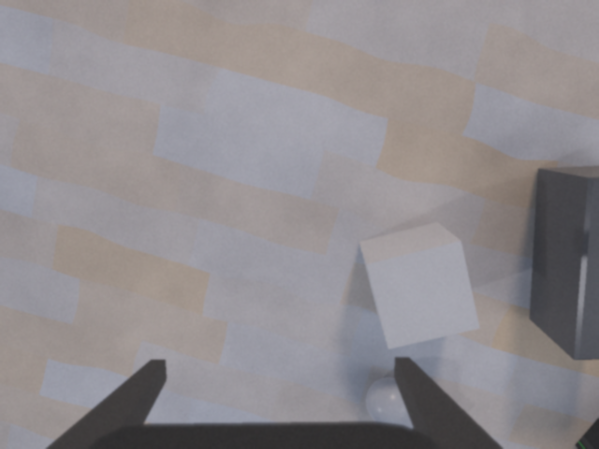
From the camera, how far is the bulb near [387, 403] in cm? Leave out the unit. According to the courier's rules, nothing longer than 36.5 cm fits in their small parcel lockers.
22.1
